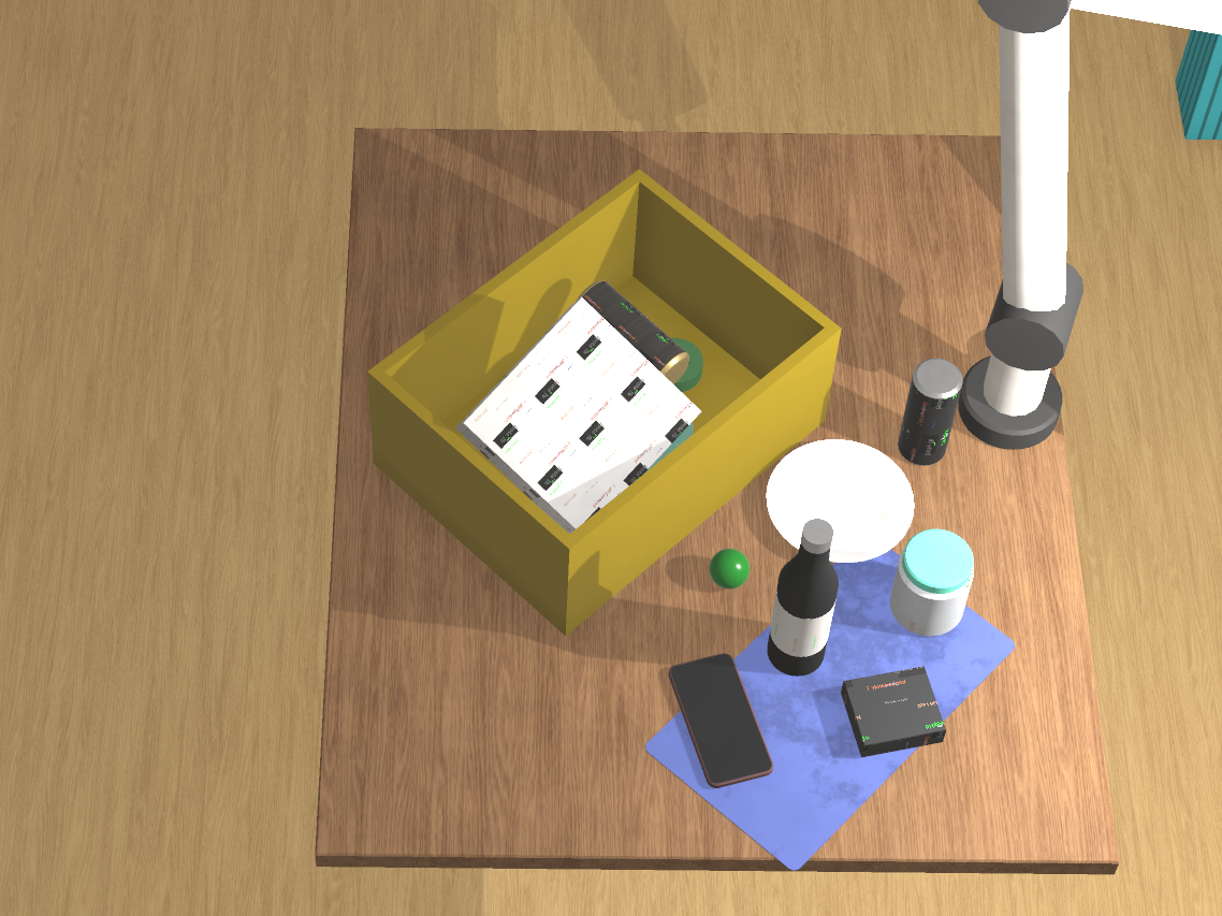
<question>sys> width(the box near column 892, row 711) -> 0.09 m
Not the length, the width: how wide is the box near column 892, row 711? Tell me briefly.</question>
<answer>From what you told me, 0.09 m.</answer>
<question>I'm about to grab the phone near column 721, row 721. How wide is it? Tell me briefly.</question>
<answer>0.07 m</answer>
